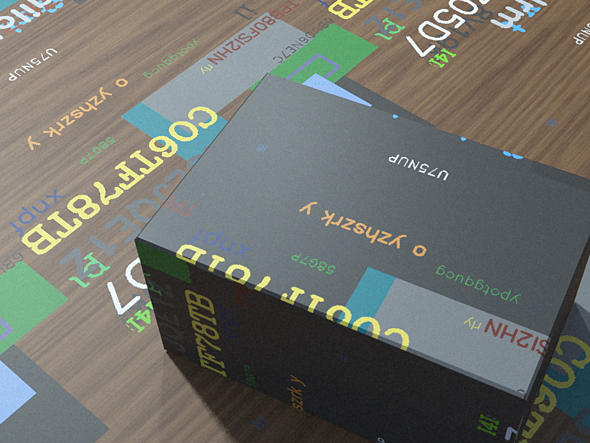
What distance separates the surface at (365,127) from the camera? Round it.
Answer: About 29 cm
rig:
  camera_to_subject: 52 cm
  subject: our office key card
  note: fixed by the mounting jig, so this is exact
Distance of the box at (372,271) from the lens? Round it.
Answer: About 26 cm
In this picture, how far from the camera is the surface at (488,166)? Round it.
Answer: About 28 cm
